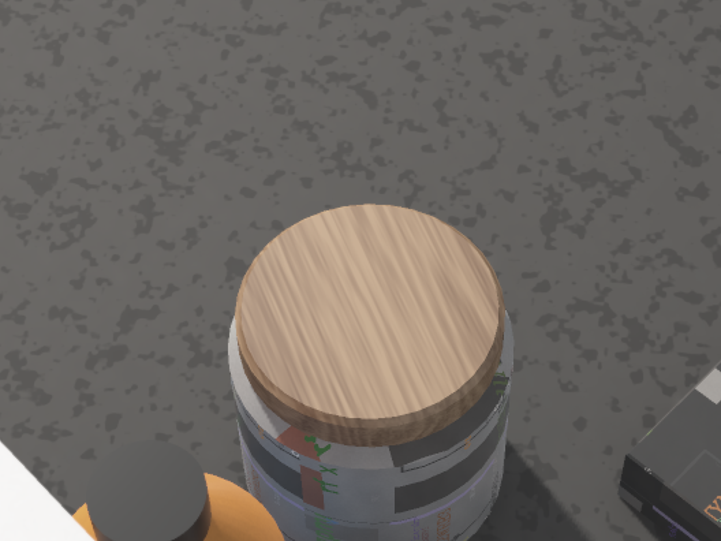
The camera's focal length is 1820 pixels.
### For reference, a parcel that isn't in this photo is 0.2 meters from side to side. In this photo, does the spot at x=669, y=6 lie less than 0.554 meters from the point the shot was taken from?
Nope.

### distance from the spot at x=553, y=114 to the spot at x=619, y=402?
0.134 meters.

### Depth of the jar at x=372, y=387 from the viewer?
0.534 meters.

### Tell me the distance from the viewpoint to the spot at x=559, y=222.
0.69 meters.

